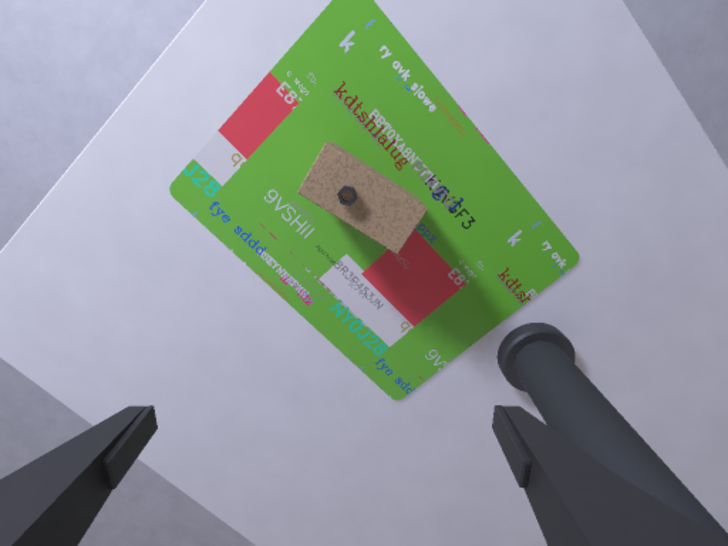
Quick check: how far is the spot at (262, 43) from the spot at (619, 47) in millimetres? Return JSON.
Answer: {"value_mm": 358}
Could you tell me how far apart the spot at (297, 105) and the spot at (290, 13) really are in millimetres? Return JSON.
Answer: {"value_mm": 85}
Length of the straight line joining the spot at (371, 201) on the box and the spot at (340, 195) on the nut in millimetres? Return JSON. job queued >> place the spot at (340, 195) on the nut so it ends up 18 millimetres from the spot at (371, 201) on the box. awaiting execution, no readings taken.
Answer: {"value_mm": 30}
